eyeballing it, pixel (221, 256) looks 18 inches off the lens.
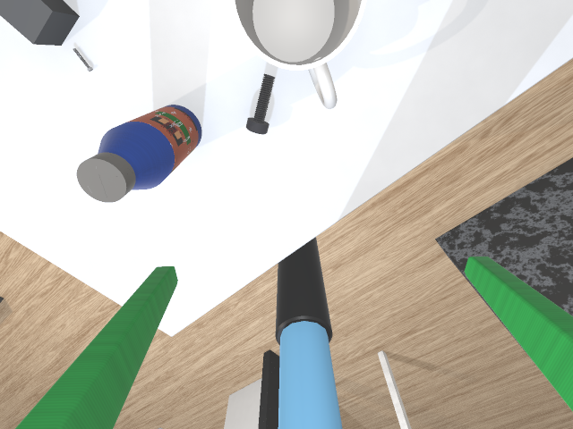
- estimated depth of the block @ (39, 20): 9.1 inches
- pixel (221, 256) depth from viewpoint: 15.4 inches
